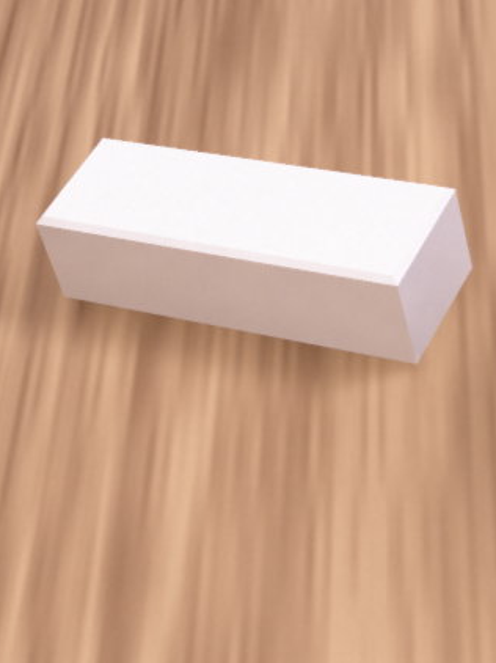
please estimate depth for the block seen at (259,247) 34cm
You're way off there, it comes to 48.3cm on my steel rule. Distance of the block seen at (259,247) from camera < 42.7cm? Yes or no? no
